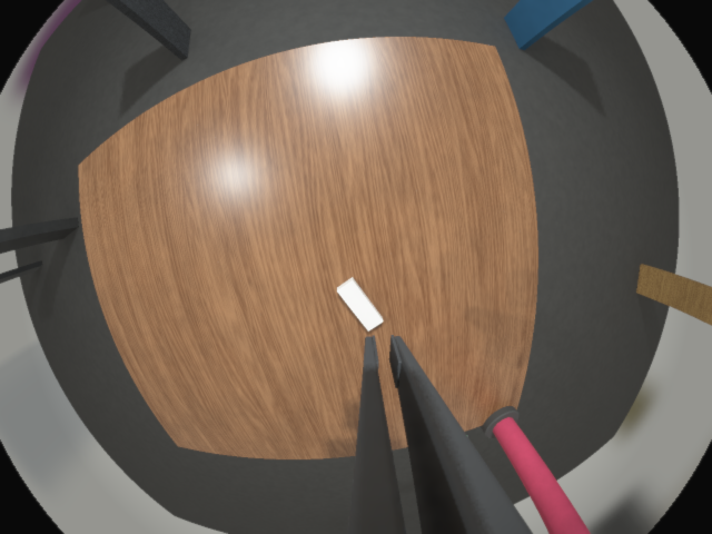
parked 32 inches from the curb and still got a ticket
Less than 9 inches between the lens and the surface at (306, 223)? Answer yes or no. no
